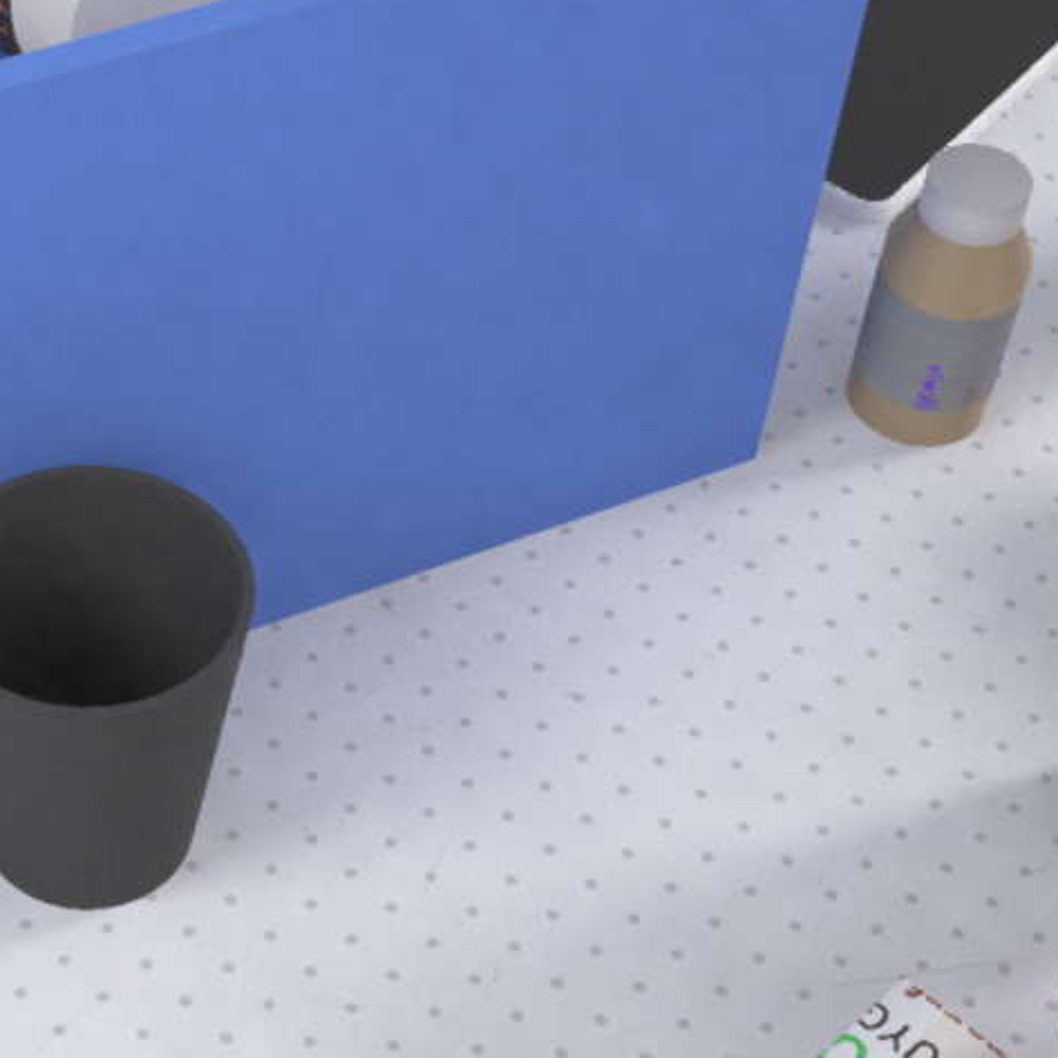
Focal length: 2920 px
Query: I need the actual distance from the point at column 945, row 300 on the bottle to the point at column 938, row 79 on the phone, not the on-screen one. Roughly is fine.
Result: 7 inches.
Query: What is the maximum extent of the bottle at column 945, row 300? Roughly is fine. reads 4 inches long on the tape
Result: 4 inches.
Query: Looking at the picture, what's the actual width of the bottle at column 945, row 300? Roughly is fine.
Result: 2 inches.
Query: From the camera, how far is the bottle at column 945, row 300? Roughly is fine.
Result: 36 inches.
